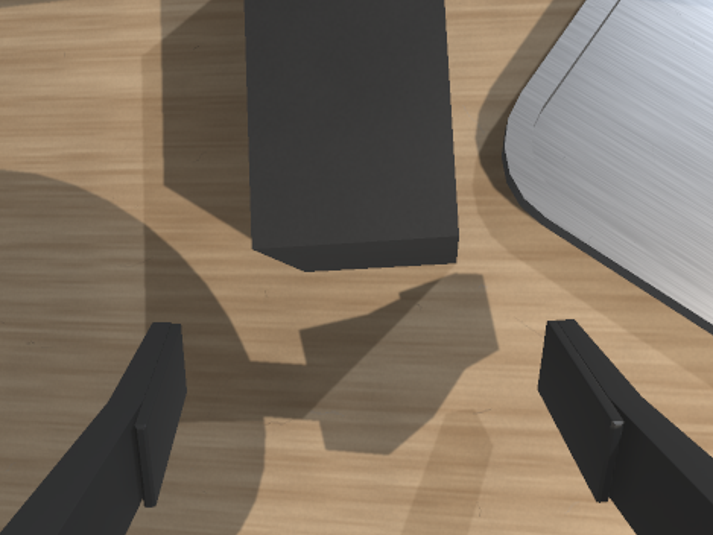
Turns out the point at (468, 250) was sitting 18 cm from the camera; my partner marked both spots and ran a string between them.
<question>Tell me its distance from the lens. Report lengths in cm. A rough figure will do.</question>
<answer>The camera is separated from the point at (468, 250) by 18 cm.</answer>
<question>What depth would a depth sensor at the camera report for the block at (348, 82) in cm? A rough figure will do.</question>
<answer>The range from the camera to the block at (348, 82) is 13 cm.</answer>
